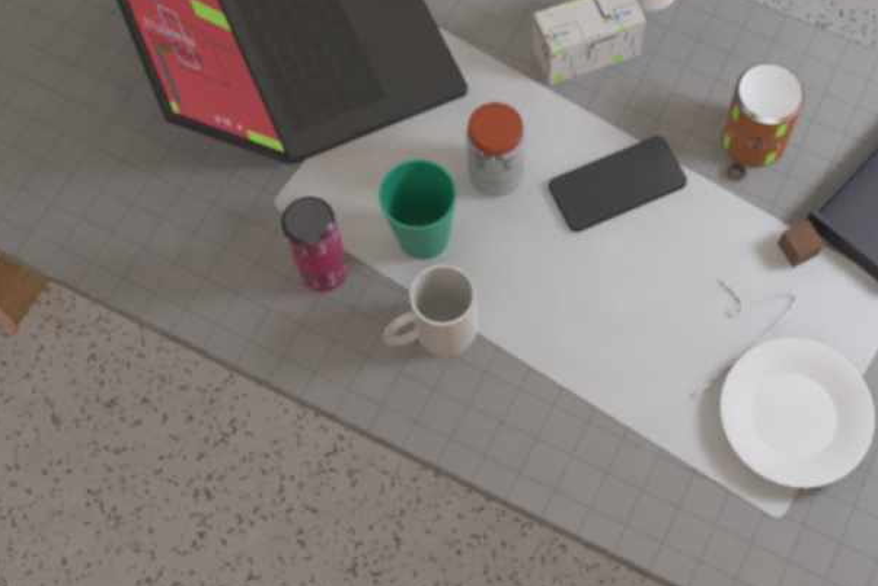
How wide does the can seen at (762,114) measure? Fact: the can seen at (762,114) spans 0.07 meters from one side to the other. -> 0.07 meters
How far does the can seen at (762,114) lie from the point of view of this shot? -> approximately 1.36 meters
